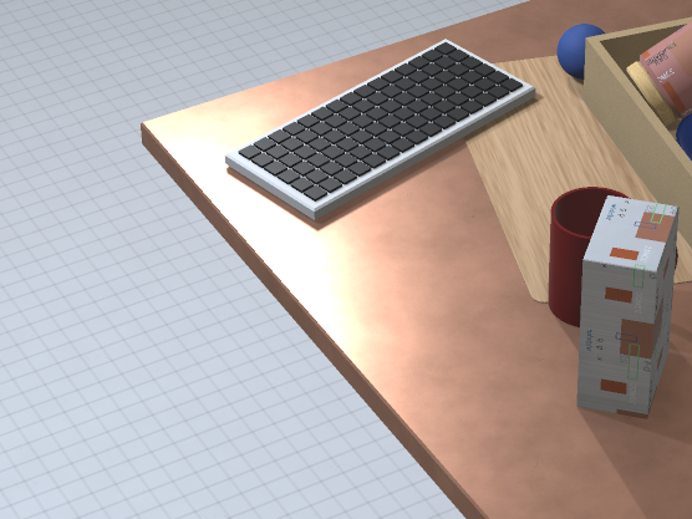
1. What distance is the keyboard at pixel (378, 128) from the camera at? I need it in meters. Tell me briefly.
2.34 m from the camera.
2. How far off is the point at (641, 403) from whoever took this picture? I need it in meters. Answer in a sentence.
The point at (641, 403) sits about 2.01 m away.
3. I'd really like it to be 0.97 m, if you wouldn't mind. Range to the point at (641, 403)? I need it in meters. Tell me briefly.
Close to 2.01 m.
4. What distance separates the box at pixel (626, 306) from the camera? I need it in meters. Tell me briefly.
Looks like 1.95 m.
